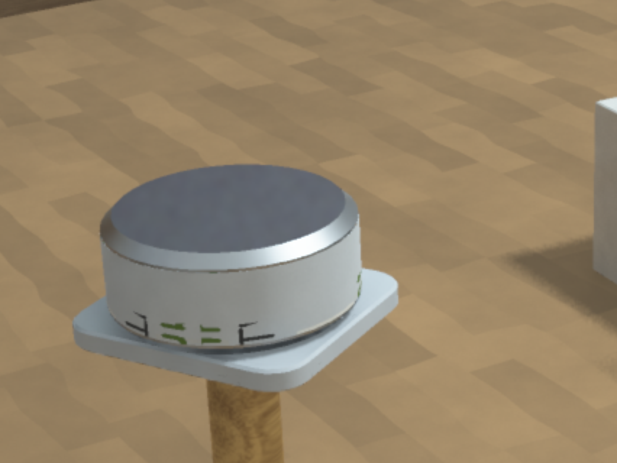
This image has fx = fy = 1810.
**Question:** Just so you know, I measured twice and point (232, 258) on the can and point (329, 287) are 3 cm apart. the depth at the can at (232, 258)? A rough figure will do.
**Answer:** 47 cm

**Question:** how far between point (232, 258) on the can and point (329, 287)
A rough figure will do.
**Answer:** 3 cm

